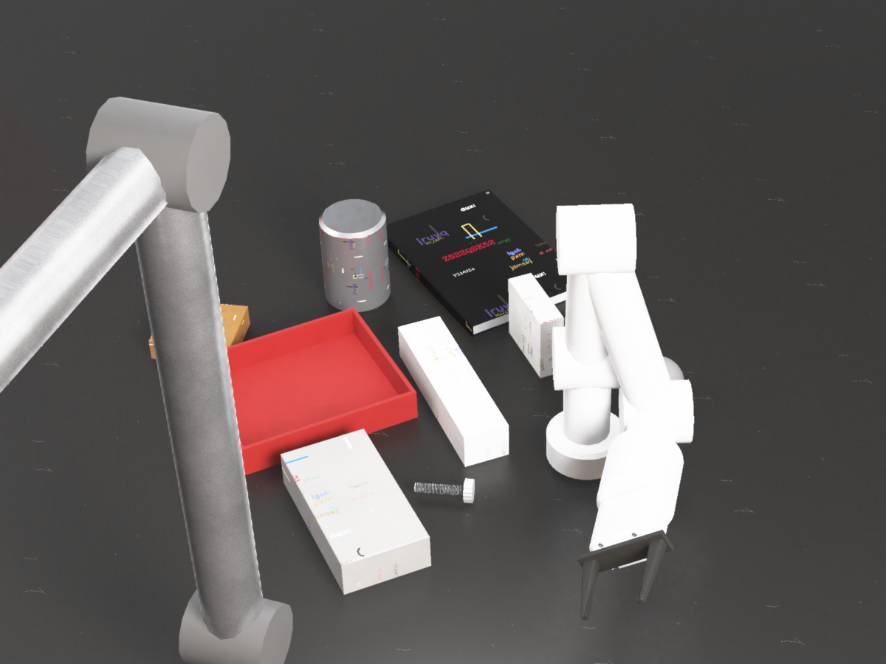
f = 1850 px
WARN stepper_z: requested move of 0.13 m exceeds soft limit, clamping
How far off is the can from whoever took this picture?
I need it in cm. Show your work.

True span ≈ 12.8 cm
Edge pixels: (350, 199), (359, 313)
Span in the image = √((359 - 350)² + (313 - 199)²) = 114 px
Distance from the camera = focal length · true span / span in the image = 1850 · 12.8 / 114 = 207.7 cm
